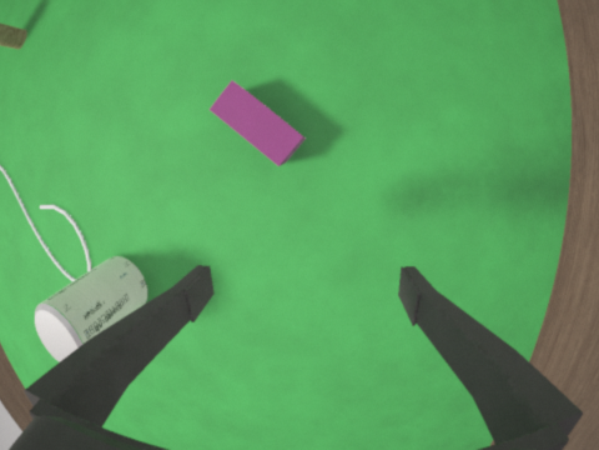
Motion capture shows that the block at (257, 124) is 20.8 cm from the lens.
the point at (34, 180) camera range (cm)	27.6
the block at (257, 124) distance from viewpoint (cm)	20.8
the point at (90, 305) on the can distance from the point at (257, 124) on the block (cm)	20.5
